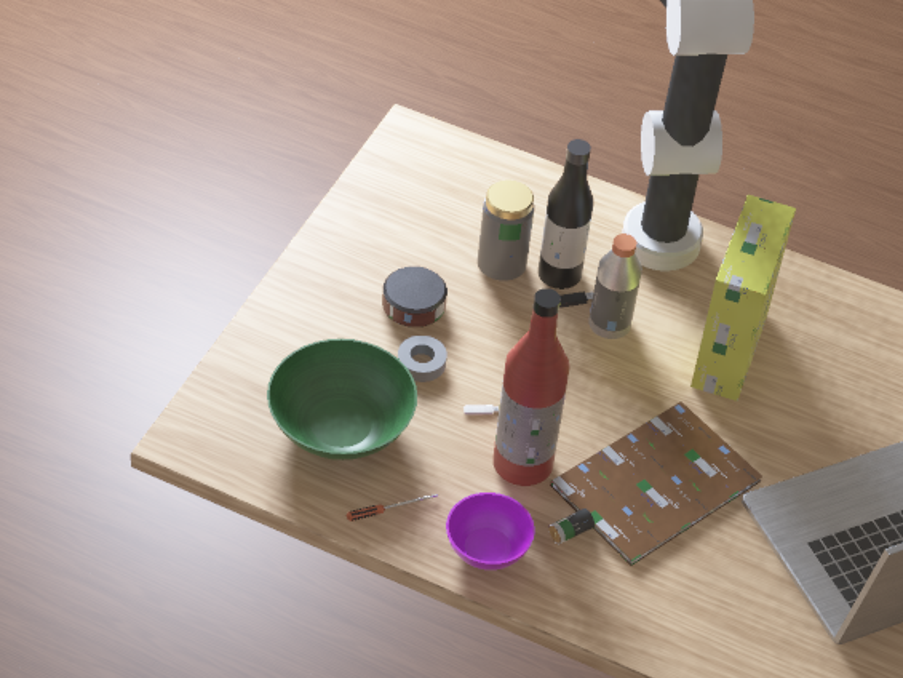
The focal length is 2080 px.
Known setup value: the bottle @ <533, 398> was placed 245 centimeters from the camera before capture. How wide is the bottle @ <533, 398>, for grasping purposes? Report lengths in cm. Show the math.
Distance from the camera = 245.0 cm (as stated)
Edge pixels: (502, 382), (564, 391)
Span in the image = √((564 - 502)² + (391 - 382)²) = 63 px
True span = distance from the camera · span in the image / focal length = 245.0 · 63 / 2080 = 7.4 cm
